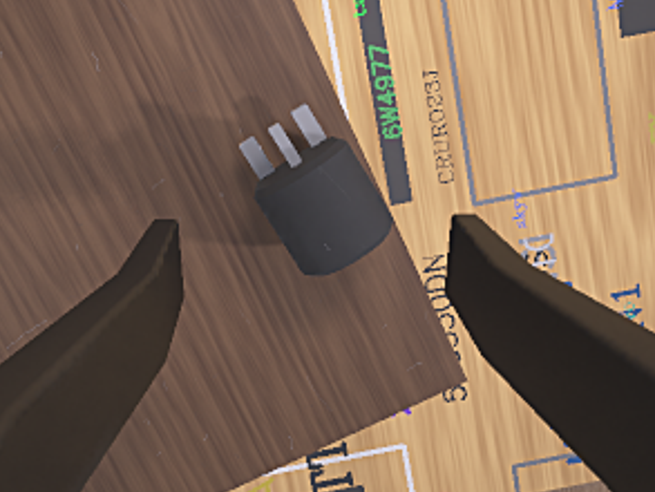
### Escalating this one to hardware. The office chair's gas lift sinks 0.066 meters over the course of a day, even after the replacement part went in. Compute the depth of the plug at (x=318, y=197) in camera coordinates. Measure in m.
0.162 meters

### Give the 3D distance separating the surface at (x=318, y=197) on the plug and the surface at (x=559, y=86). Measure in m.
0.114 meters

